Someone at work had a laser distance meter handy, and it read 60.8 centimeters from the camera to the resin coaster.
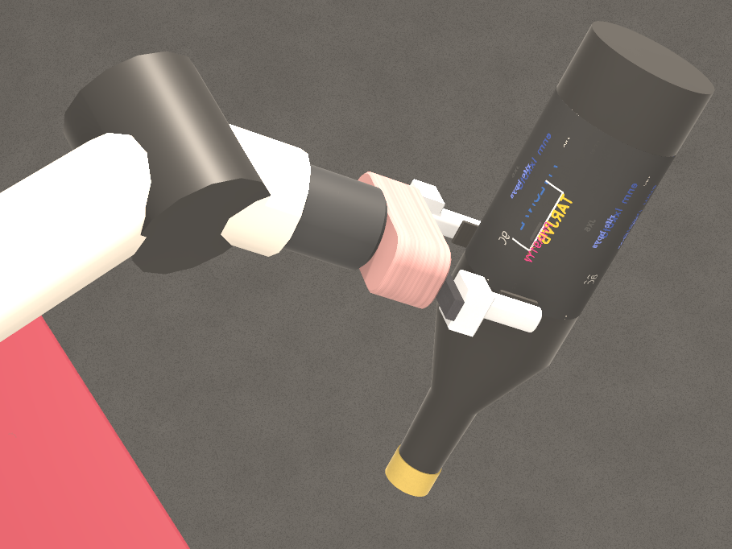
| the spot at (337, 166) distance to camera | 232.4 centimeters |
